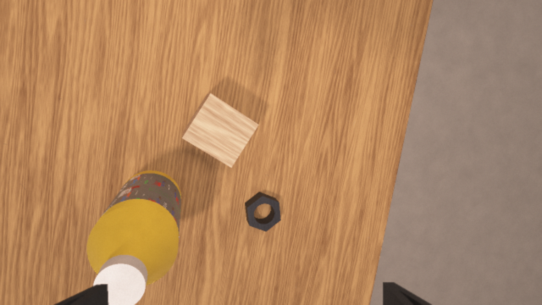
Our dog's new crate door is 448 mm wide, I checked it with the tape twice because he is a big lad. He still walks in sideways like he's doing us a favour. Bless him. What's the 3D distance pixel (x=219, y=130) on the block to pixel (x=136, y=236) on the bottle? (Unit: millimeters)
133 mm or so.
